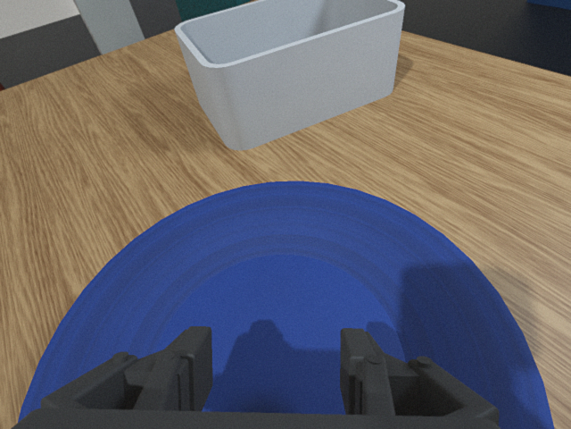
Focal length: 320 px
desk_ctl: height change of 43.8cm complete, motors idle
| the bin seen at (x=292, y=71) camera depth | 26cm |
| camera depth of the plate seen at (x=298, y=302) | 18.4cm |
